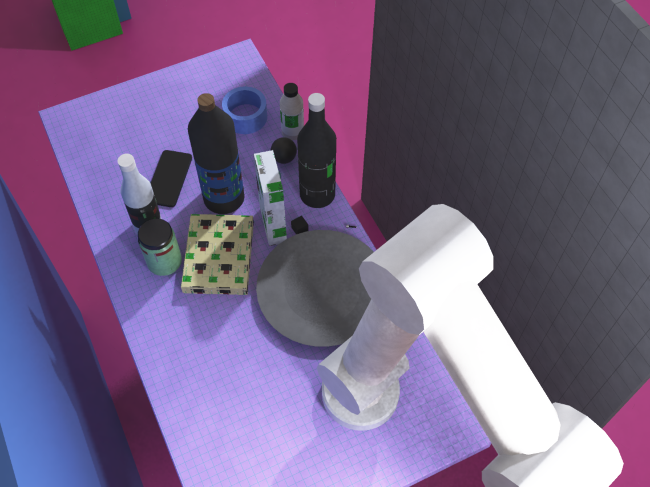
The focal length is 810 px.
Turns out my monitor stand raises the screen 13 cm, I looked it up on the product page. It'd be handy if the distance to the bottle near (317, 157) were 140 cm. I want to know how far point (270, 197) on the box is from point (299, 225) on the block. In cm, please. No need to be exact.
Around 16 cm.

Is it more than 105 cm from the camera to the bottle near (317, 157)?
yep

